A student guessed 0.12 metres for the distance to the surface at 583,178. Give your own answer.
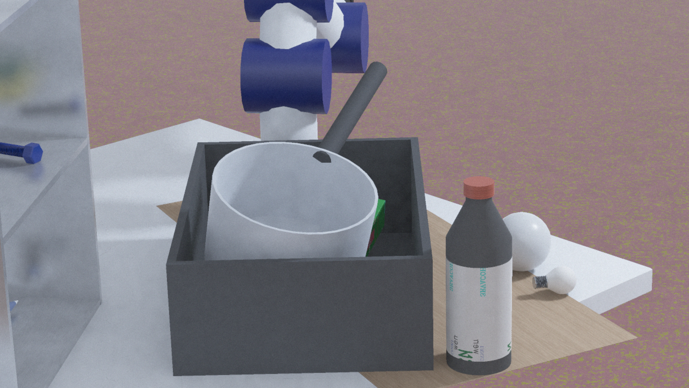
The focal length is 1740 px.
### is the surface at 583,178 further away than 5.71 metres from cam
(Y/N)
N.

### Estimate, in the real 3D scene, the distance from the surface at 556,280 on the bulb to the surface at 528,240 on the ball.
0.06 metres.

